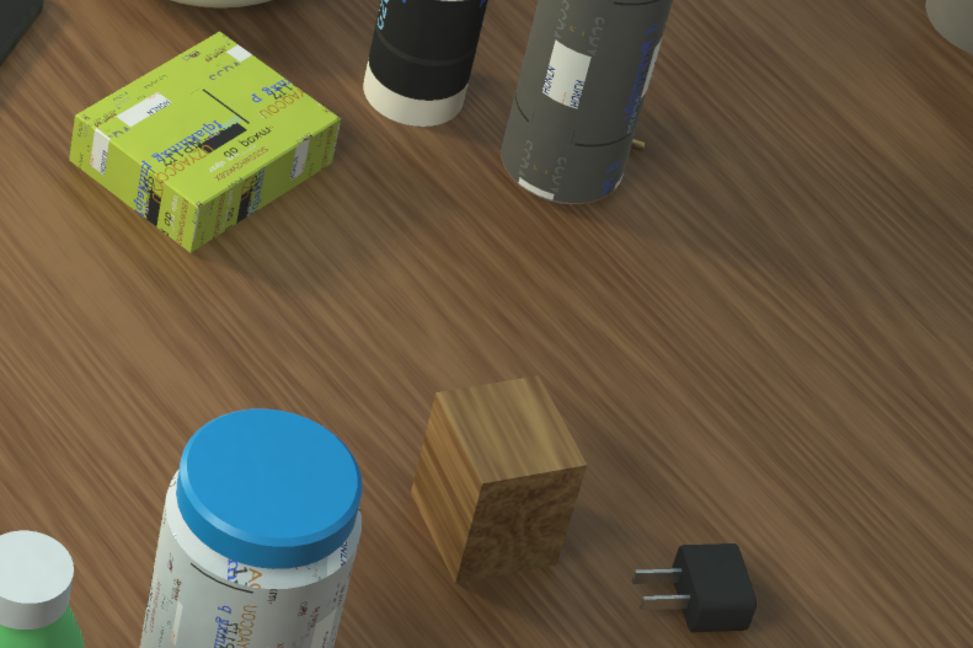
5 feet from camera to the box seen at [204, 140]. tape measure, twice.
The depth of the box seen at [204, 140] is 5 feet.
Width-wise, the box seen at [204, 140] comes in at 0.3 feet.
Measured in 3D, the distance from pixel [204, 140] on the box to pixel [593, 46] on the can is 0.6 feet.
